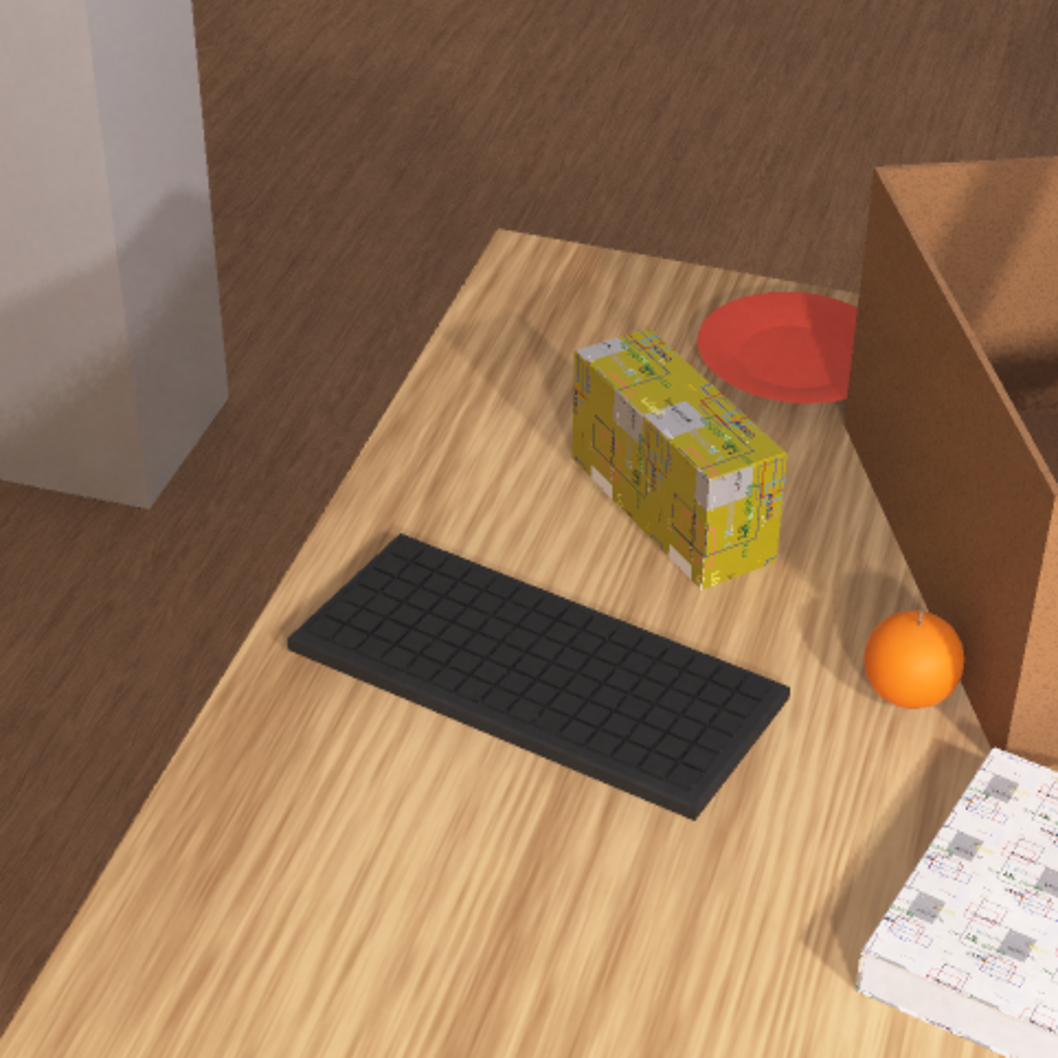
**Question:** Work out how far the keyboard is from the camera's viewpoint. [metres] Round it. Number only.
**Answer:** 1.5

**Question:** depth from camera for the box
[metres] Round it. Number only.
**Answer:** 1.5

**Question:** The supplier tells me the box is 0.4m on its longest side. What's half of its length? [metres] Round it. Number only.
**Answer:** 0.2

